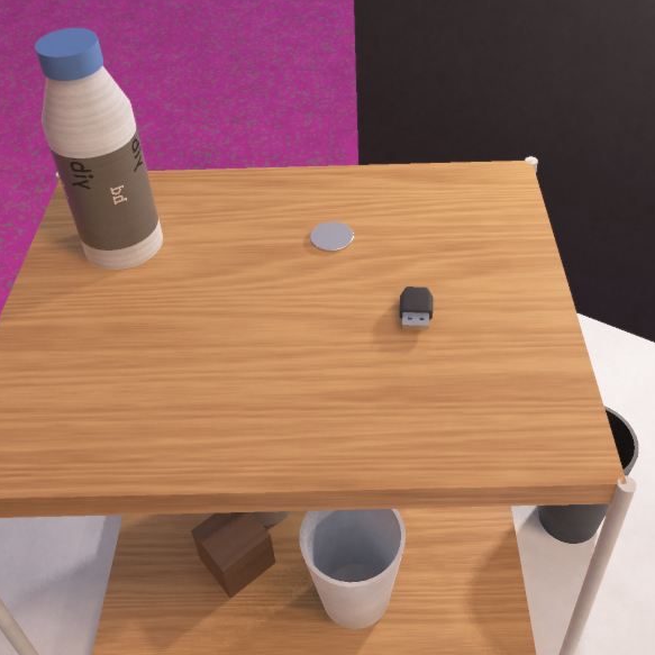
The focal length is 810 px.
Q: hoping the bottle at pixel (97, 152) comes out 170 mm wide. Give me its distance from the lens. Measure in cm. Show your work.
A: Physical size ≈ 4.5 cm
Opposite edges: (53, 161), (137, 135)
Size in pixels = √((137 - 53)² + (161 - 135)²) = 88 px
Depth = focal length · physical size / size in pixels = 810 · 4.5 / 88 = 41.4 cm
